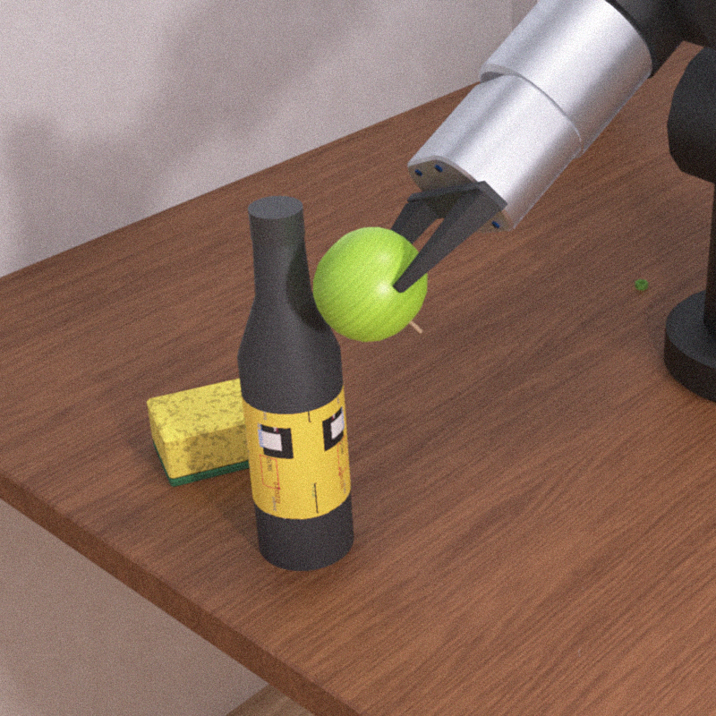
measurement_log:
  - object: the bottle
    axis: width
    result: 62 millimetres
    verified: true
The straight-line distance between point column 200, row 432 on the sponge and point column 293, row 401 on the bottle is 163 millimetres.
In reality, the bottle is 62 millimetres wide.
